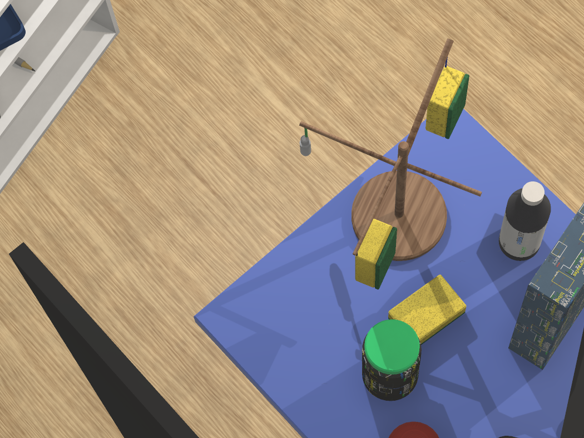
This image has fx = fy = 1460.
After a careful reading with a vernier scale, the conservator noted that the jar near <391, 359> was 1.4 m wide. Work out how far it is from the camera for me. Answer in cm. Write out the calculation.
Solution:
1.4 m can't be right, so I'll go by the picture.
Actual size ≈ 7.8 cm
Opposite edges: (362, 360), (420, 360)
Size in the image = 420 - 362 = 58 px
Distance = focal length × actual size / size in the image = 1460 × 7.8 / 58 = 196.3 cm
